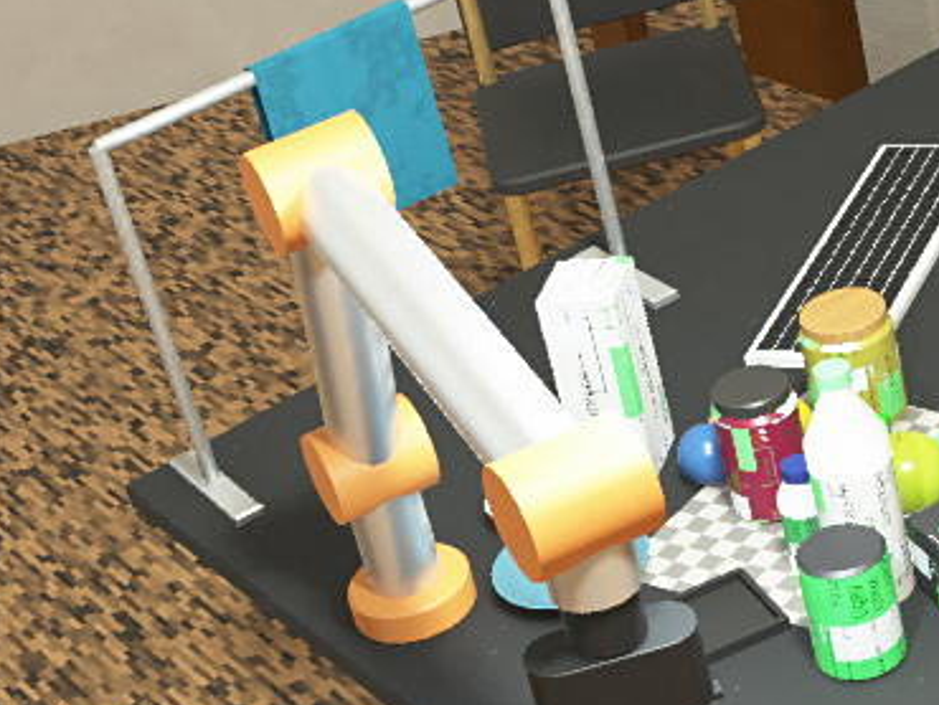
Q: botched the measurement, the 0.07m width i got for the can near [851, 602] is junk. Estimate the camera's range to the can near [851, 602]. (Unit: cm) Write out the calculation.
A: Real span ≈ 7.2 cm
Edge pixels: (805, 610), (895, 593)
Span in the image = sqrt((895 - 805)^2 + (610 - 593)^2) = 92 px
Focal length ≈ 2600 px
Depth = focal length * real span / span in the image = 2600 * 7.2 / 92 = 203.5 cm
